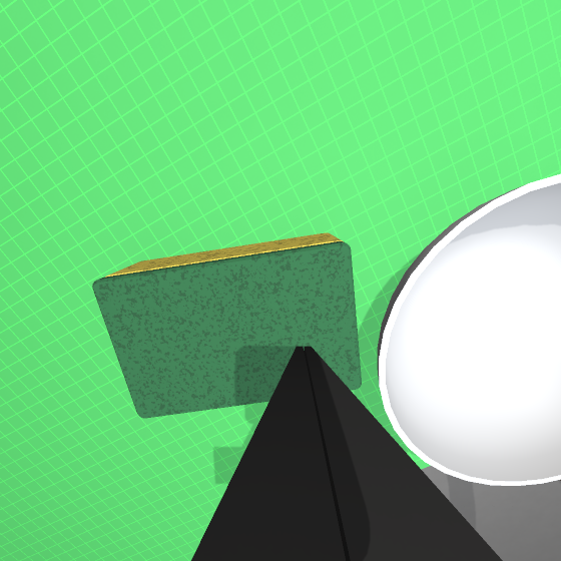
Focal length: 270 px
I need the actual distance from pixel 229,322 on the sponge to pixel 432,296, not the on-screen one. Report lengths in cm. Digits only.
11.1
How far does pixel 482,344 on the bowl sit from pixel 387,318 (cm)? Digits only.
8.8
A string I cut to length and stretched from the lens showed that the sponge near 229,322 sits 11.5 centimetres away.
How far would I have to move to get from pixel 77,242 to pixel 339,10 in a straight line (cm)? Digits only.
16.6
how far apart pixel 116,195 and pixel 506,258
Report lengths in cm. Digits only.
20.5
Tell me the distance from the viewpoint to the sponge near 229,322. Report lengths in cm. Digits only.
11.5
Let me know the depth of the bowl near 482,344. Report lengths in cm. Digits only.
15.9
